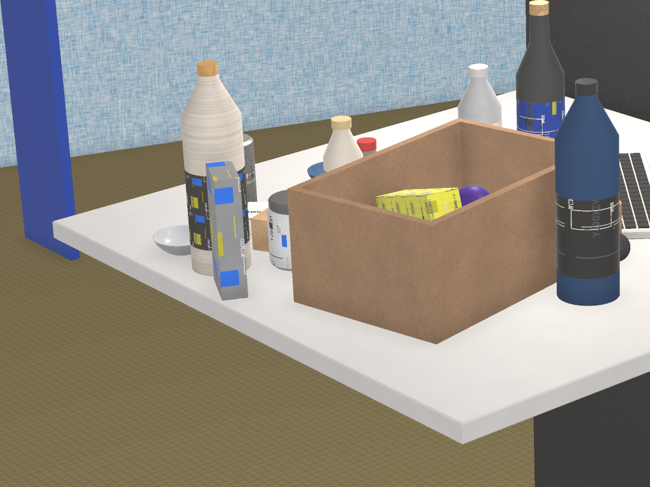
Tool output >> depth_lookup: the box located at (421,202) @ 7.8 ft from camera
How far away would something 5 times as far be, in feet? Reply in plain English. Going by the figure you gave, it's 39 ft.
